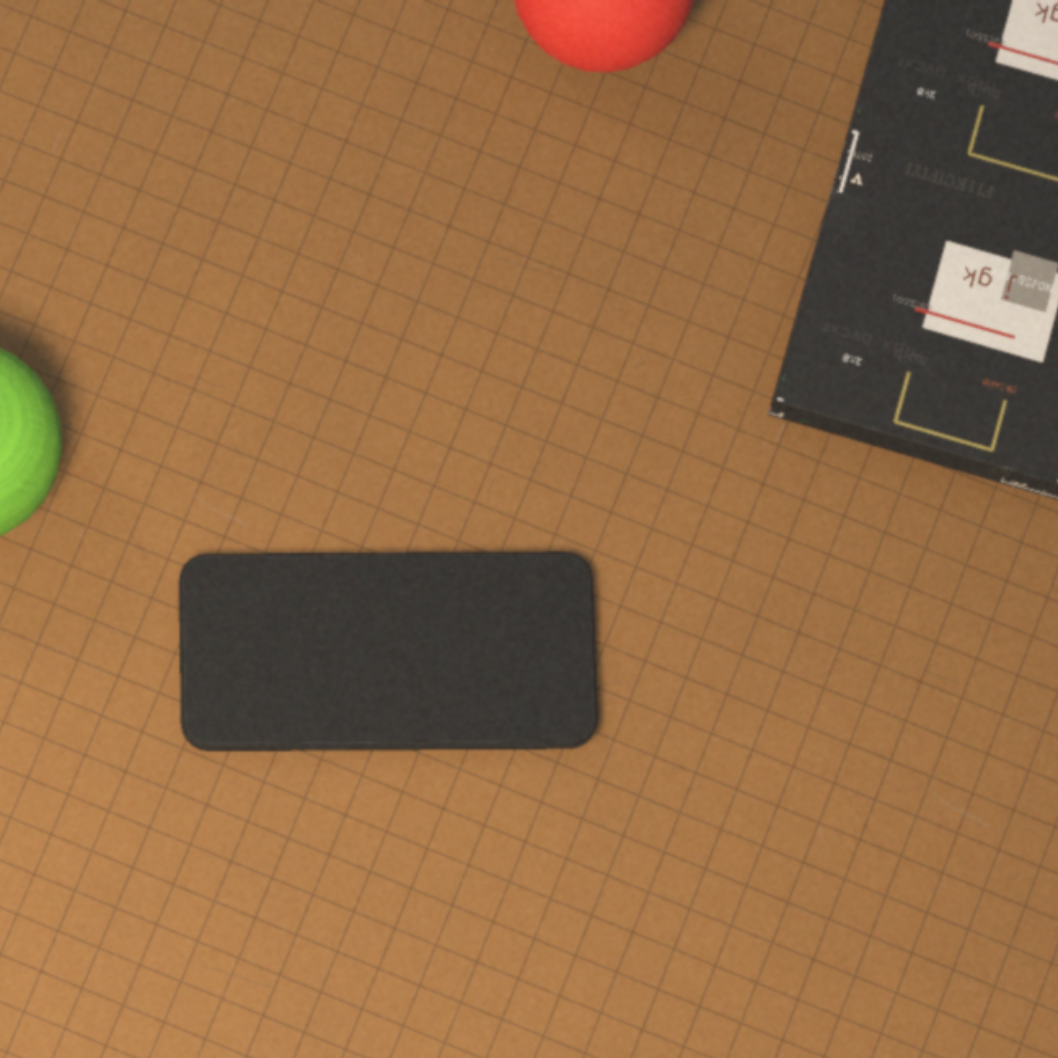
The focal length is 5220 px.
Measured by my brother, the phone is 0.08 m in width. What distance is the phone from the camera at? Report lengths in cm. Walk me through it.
Physical span = 8.0 cm, as given
Opposite edges: (387, 553), (388, 749)
Span in pixels = sqrt((388 - 387)^2 + (749 - 553)^2) = 196 px
Depth = focal length * physical span / span in pixels = 5220 * 8.0 / 196 = 213.1 cm
